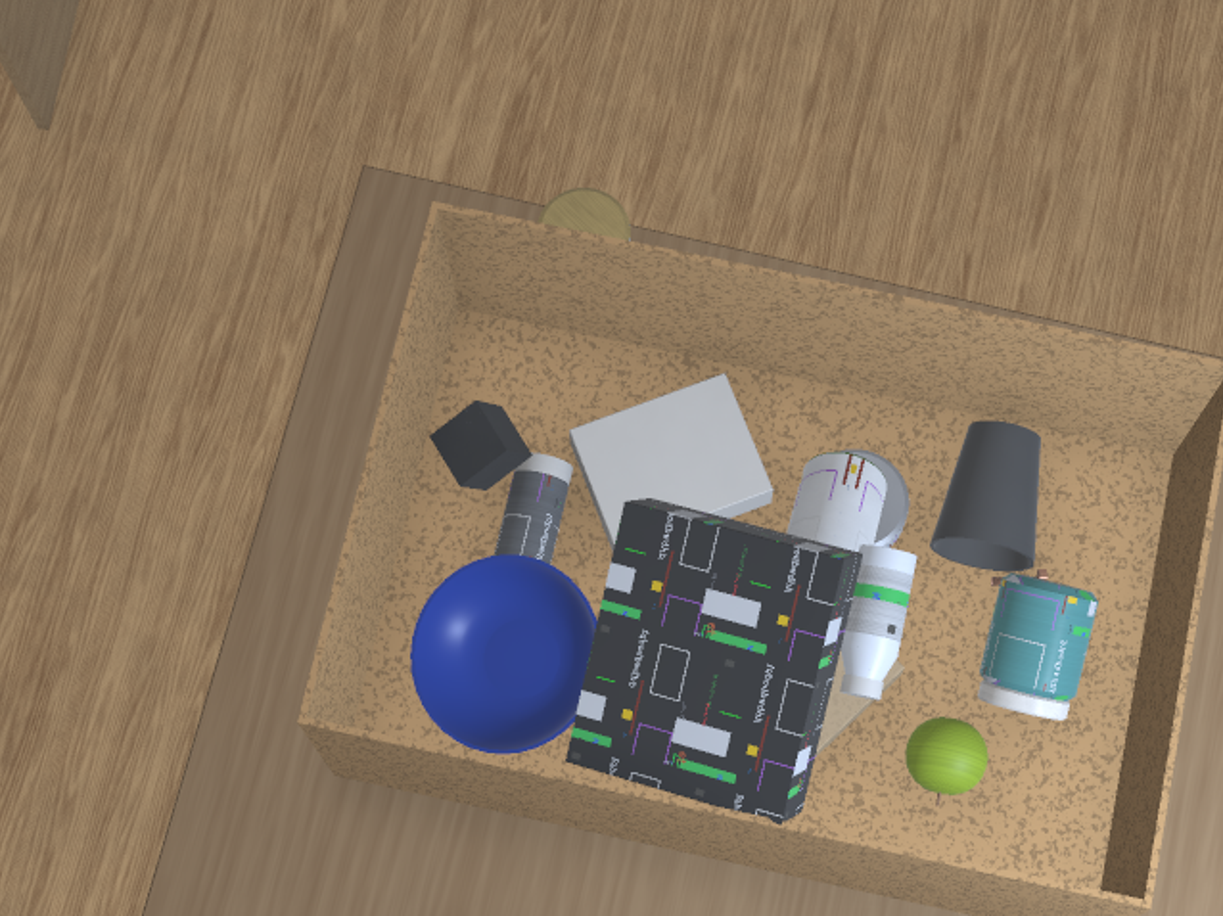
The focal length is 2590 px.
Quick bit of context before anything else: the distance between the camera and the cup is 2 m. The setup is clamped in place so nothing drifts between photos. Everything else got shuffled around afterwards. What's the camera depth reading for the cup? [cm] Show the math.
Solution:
Depth = 200.0 cm (your figure)
There's nothing to calculate: the depth is 200.0 cm.
